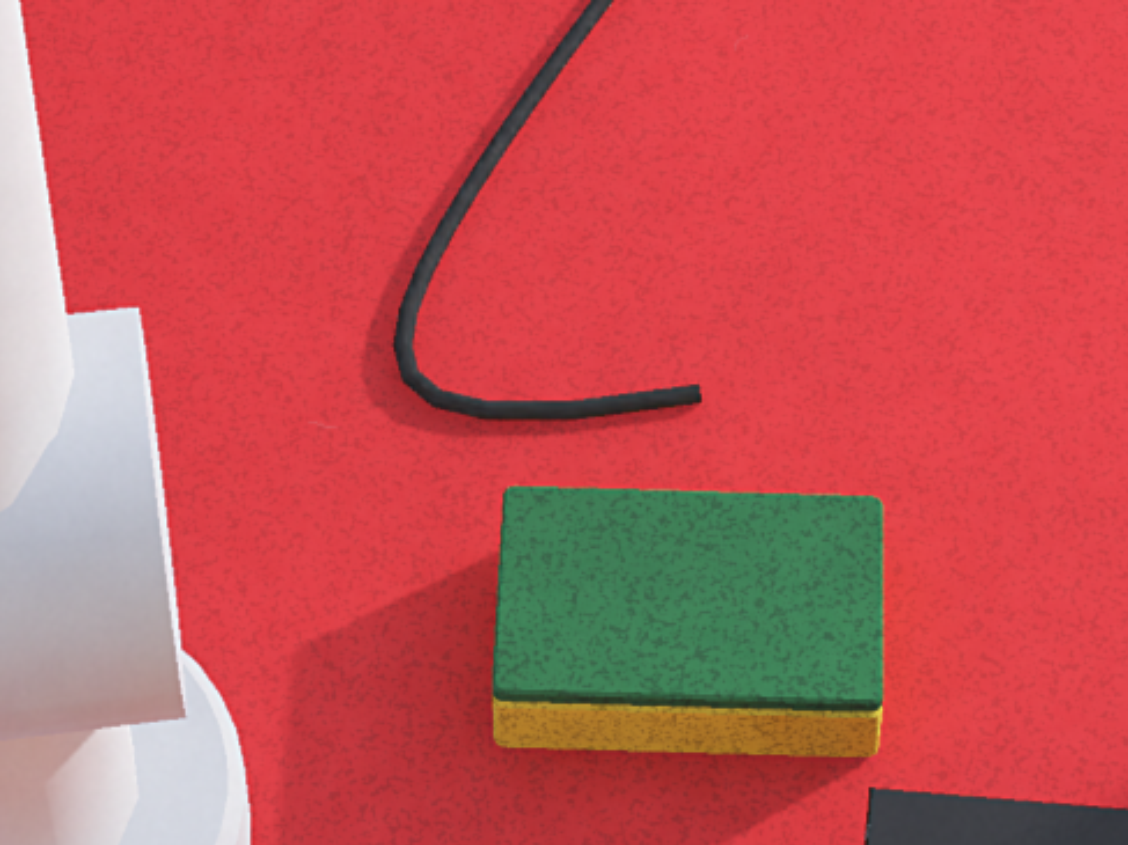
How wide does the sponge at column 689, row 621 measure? about 7.4 cm
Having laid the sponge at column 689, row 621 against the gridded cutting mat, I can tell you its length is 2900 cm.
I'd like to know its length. I think there's been a mix-up: it looks like 10.5 cm, not 2900 cm.
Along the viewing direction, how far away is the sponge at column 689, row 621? about 119.3 cm
